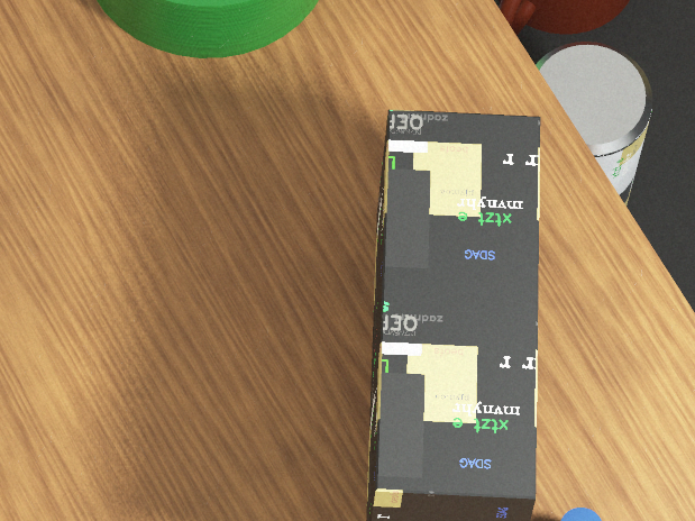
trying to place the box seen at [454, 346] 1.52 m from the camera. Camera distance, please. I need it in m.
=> ~1.34 m.
